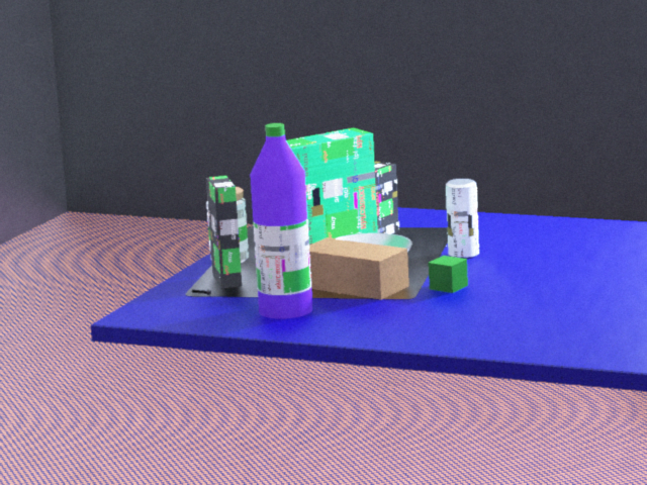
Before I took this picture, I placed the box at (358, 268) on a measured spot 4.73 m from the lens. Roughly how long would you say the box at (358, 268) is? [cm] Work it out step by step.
Distance from the camera = 473.0 cm (as stated)
Opposite edges: (310, 262), (407, 276)
Size in the image = sqrt((407 - 310)^2 + (276 - 262)^2) = 98 px
Focal length: about 2220 px
Real size = distance from the camera * size in the image / focal length = 473.0 * 98 / 2220 = 20.9 cm
